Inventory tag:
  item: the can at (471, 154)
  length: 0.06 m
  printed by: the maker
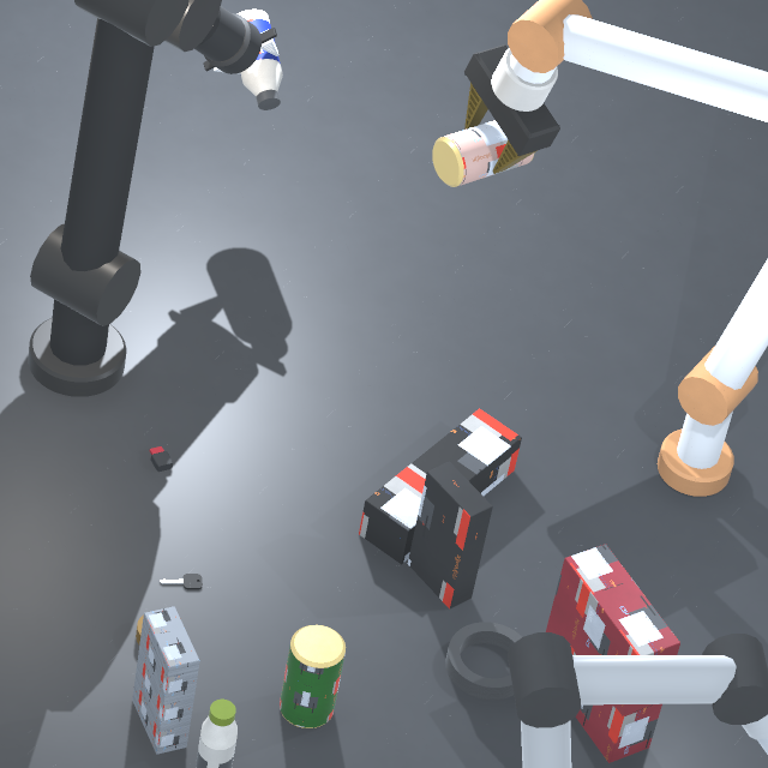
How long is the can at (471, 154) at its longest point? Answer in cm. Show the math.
True size = 6.0 cm (your figure)
Answer: 6.0 cm
